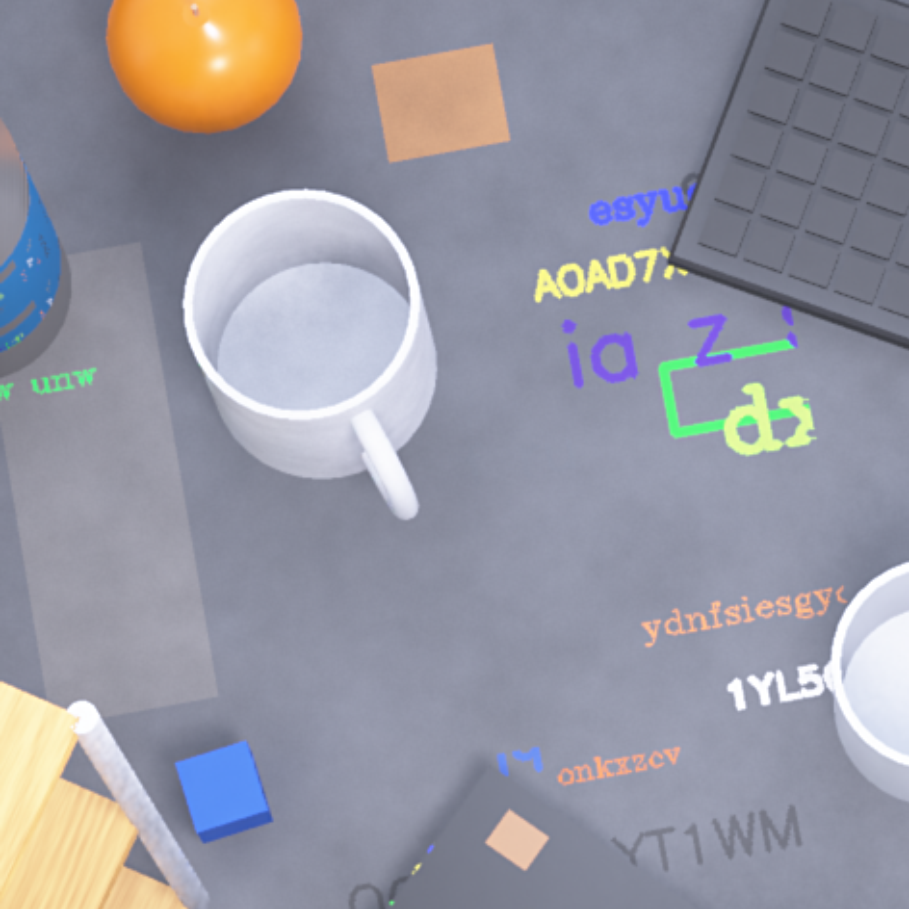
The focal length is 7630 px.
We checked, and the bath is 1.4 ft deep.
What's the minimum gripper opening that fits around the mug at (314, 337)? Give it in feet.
0.3 ft.

